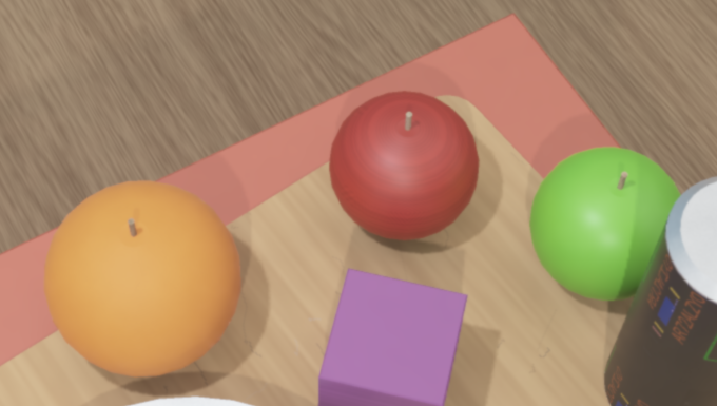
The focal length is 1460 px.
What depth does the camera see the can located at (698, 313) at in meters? About 0.503 m
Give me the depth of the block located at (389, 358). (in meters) About 0.566 m
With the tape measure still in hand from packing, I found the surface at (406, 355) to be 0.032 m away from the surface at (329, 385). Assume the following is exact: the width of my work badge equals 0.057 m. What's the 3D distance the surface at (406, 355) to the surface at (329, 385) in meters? 0.032 m
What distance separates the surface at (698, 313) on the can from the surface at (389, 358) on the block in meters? About 0.124 m
